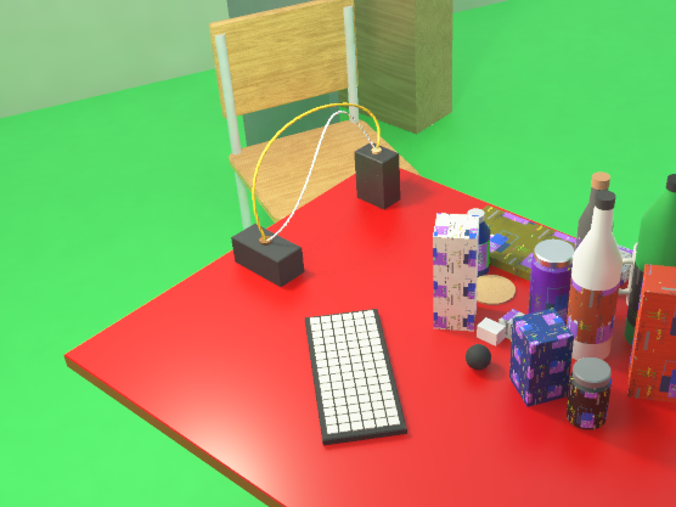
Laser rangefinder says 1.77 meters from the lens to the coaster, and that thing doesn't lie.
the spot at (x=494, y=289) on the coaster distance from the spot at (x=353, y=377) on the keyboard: 0.34 meters
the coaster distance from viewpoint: 1.77 meters
